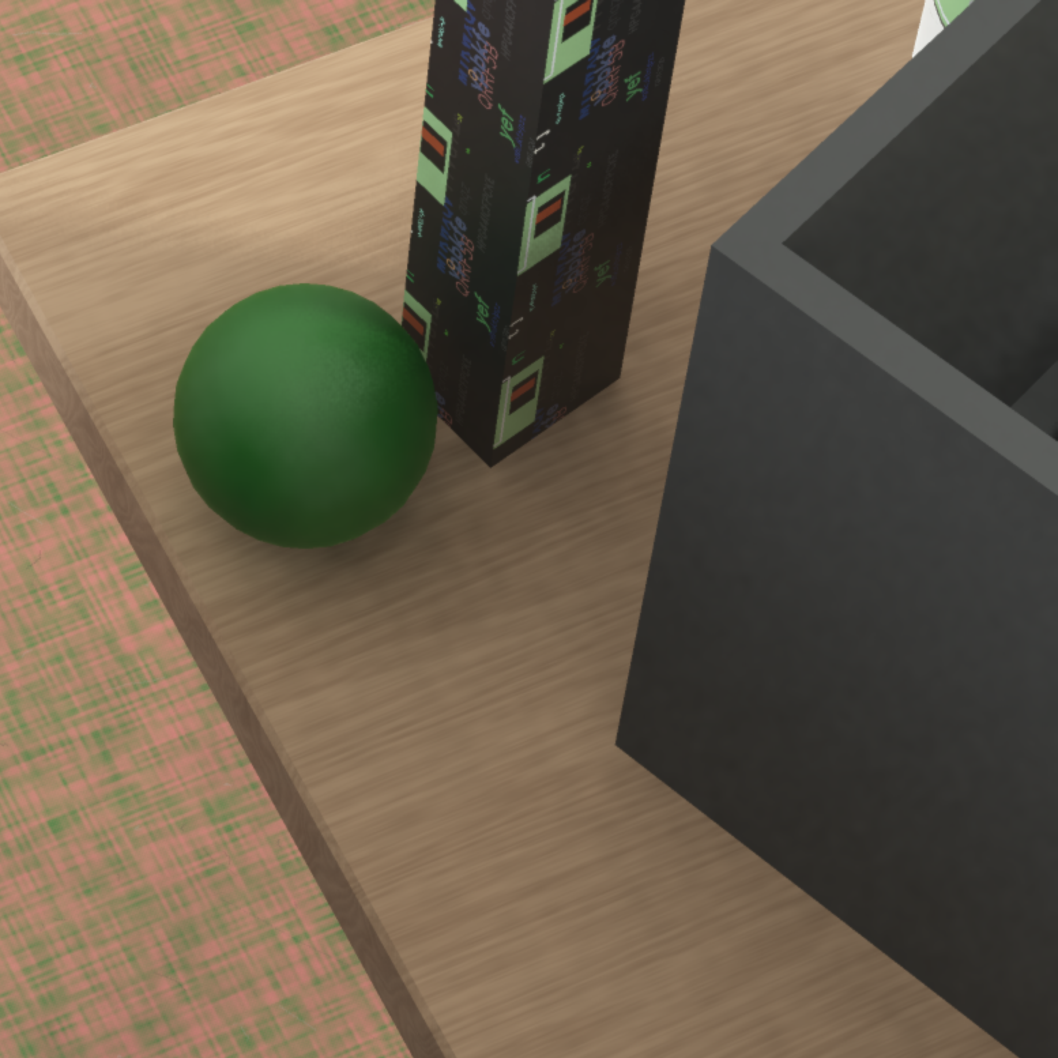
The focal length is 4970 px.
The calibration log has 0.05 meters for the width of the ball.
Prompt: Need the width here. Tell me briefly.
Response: It's 0.05 meters, as stated.

